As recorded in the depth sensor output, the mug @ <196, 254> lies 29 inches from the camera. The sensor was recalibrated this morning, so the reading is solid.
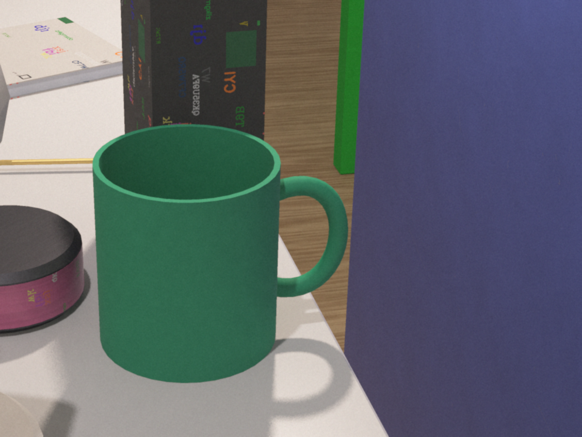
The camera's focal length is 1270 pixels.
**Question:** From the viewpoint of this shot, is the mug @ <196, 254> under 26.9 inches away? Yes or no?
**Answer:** no

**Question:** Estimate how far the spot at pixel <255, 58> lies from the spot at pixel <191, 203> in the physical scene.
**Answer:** 6.6 inches

